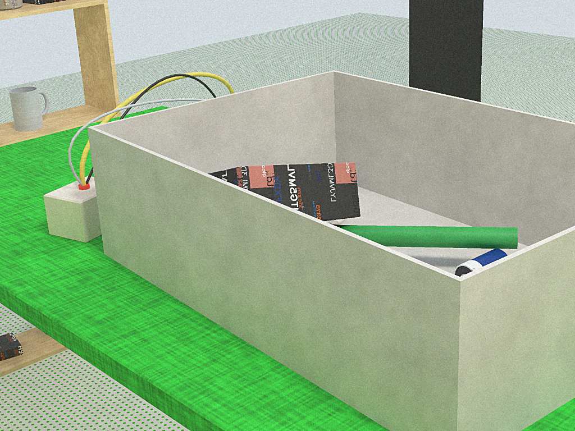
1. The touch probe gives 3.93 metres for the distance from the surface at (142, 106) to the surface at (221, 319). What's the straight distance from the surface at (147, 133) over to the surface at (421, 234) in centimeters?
37.3 centimeters
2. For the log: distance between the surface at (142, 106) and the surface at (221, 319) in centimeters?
393 centimeters
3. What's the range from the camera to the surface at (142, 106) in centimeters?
478.7 centimeters
